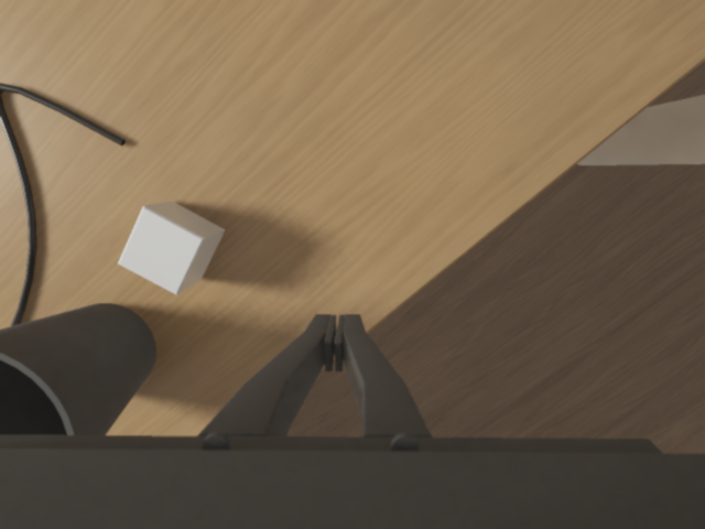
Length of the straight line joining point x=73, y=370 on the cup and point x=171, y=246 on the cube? 7.5 centimeters.
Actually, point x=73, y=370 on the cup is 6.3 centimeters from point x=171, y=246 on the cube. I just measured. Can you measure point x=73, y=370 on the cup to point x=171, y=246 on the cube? 6.3 centimeters.
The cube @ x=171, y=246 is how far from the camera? 20.3 centimeters.
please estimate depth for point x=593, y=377 87.1 centimeters.
